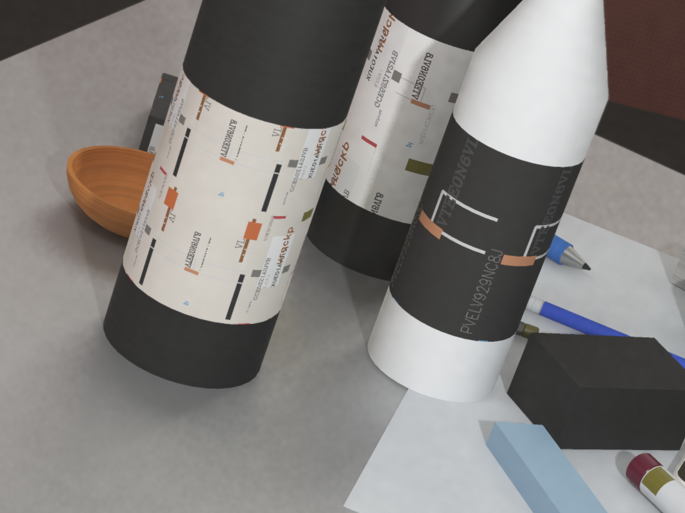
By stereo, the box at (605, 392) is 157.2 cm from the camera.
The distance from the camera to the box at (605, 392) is 157.2 cm.
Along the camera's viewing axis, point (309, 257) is 173.2 cm out.
